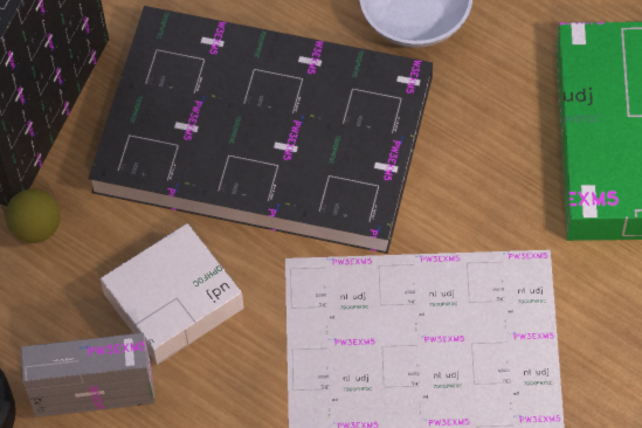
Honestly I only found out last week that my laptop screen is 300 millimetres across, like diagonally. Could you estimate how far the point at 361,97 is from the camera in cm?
181 cm
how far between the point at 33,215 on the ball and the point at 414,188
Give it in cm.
30 cm
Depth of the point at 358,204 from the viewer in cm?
177 cm
